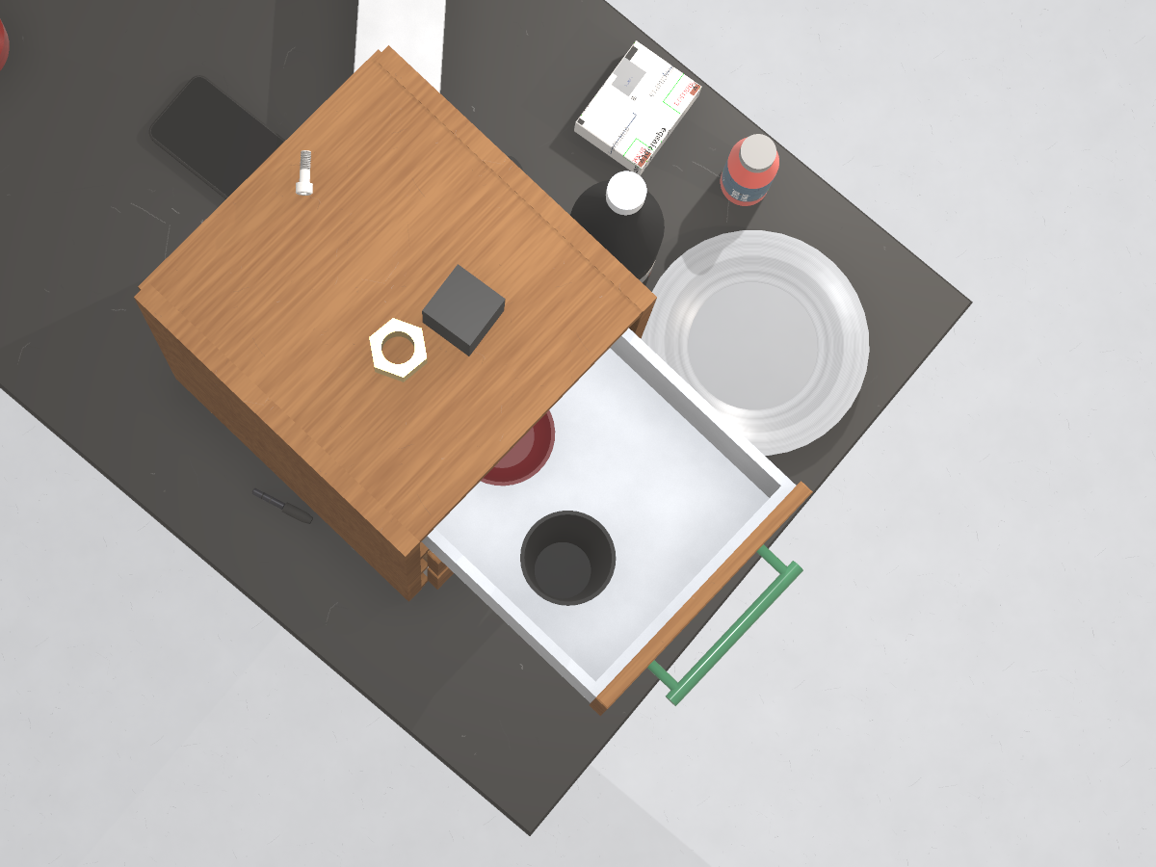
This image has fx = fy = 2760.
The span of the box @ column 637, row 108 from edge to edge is 0.07 metres.
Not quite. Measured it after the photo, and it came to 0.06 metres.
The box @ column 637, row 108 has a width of 0.06 metres.
